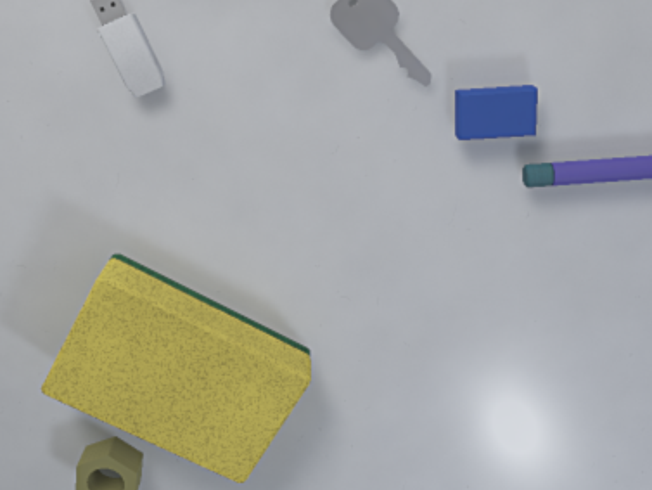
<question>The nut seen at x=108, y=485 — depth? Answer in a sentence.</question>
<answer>The scene depth at the nut seen at x=108, y=485 is 402 millimeters.</answer>
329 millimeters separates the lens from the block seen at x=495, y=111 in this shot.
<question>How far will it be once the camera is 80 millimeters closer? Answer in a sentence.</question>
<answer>That would be 249 millimeters.</answer>
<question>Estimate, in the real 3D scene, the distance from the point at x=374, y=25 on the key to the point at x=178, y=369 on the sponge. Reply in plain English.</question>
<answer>Straight-line distance, the point at x=374, y=25 on the key to the point at x=178, y=369 on the sponge: 189 millimeters.</answer>
